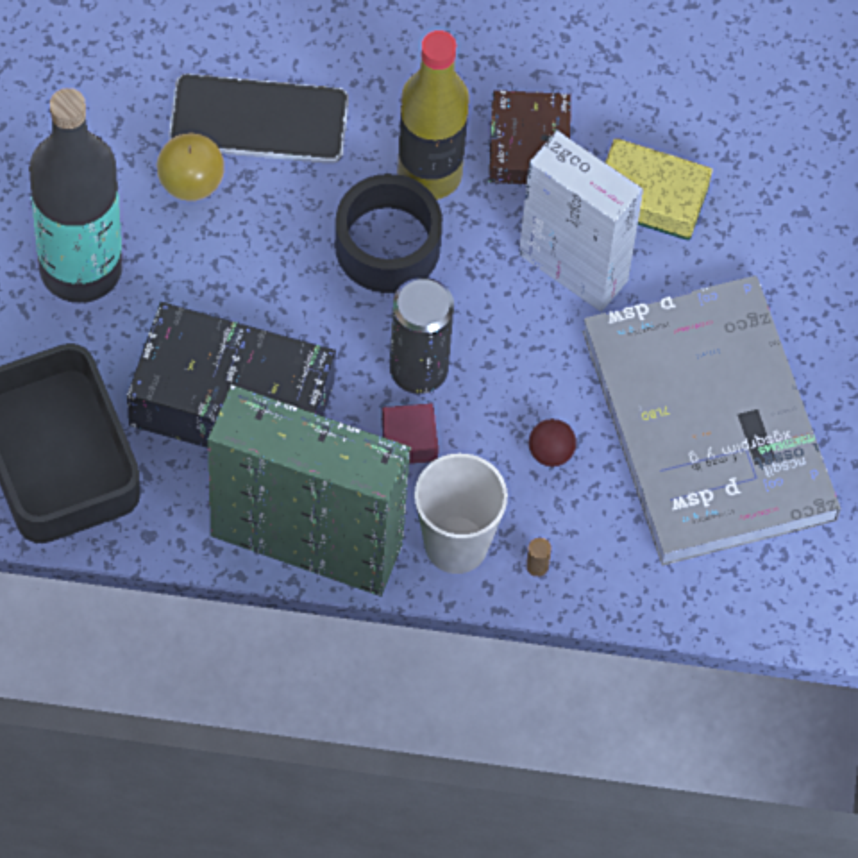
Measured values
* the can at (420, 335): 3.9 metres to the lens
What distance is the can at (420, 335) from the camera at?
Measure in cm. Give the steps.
Distance ≈ 390.0 cm (your figure)
There's nothing to calculate: the depth is 390.0 cm.
